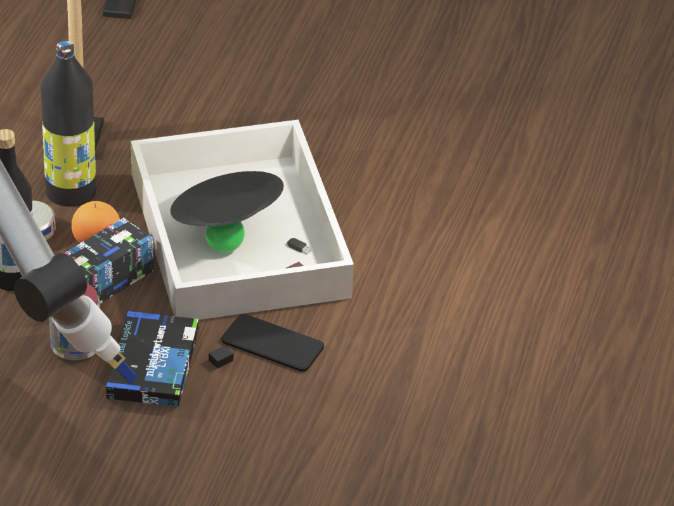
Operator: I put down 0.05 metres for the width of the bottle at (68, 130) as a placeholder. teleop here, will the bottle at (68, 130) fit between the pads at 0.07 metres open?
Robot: No
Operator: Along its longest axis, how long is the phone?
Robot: Around 0.16 metres, longest side.
